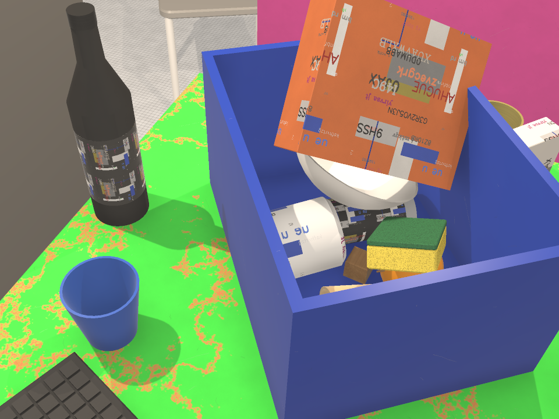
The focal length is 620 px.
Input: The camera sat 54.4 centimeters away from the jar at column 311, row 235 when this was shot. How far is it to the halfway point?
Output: It works out to 27.2 centimeters.
